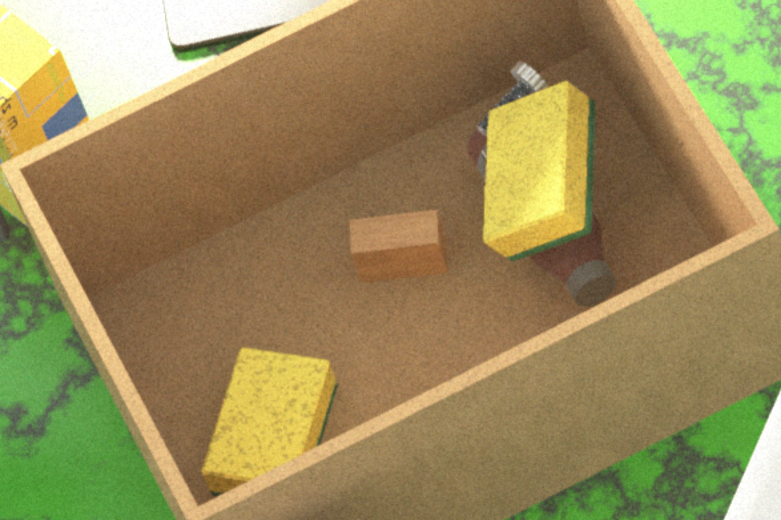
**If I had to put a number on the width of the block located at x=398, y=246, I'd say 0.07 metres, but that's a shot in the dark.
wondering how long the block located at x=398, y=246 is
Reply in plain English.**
0.06 metres end to end.

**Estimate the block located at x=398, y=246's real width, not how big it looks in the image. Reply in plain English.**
About 0.04 metres.

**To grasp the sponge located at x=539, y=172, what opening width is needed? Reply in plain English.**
About 0.07 metres.

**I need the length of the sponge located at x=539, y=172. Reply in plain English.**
Estimated 0.11 metres.

